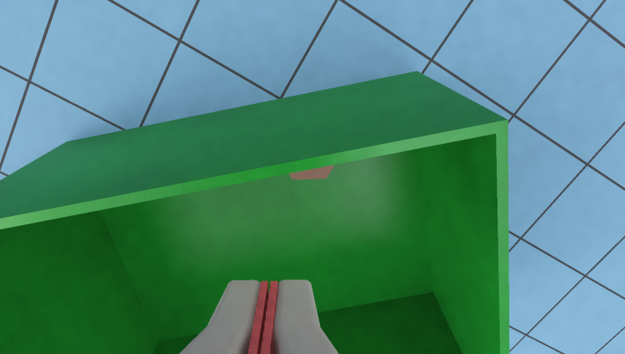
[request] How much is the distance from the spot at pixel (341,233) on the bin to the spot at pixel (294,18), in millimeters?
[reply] 104 millimetres
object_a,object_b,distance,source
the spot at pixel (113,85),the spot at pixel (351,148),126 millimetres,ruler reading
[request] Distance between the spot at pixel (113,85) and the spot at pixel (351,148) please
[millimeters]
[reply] 126 millimetres
